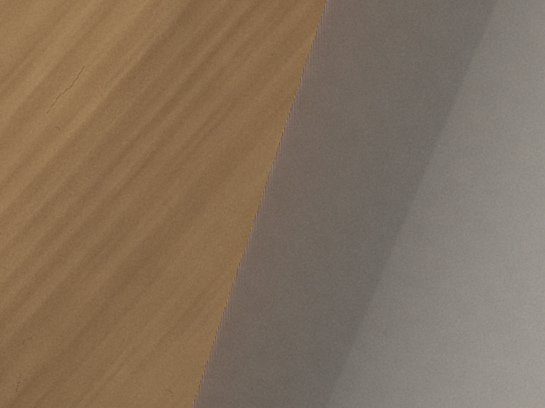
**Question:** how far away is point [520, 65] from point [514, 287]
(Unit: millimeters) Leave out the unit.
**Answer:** 37

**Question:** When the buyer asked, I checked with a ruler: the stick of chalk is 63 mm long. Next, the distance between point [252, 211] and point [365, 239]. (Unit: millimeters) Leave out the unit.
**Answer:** 293

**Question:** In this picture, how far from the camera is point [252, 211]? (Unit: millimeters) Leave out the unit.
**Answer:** 497

